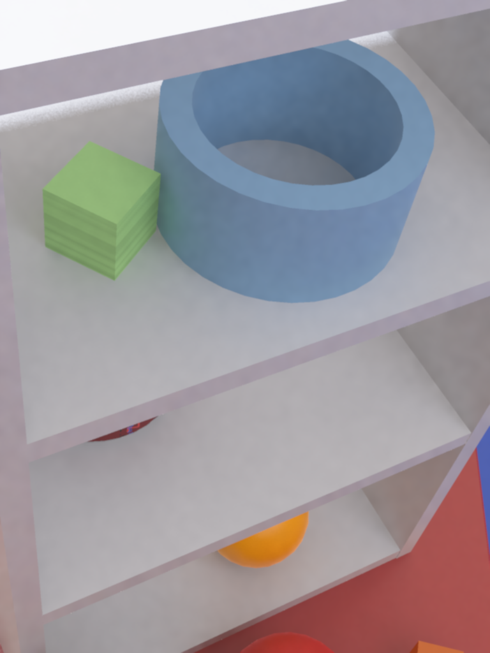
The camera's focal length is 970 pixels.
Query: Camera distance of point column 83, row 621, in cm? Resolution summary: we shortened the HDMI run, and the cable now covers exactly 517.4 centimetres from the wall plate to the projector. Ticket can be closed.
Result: 55.8 cm
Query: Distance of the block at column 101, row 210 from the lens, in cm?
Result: 32.6 cm
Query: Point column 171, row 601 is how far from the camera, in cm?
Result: 57.2 cm
